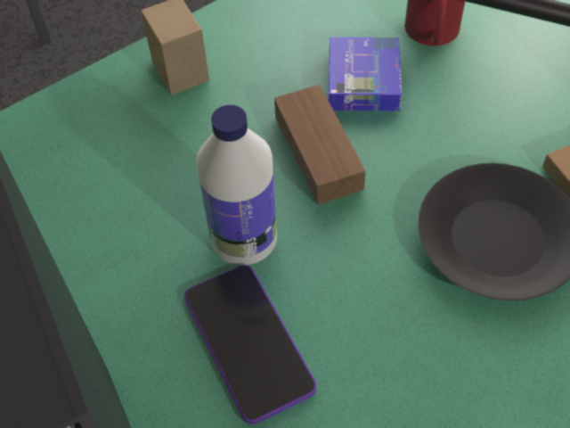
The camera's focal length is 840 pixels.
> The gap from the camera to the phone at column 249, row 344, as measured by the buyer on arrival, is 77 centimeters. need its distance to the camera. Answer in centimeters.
77 centimetres
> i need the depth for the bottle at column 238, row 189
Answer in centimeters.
72.4 centimetres
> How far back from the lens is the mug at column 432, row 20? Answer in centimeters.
96 centimetres
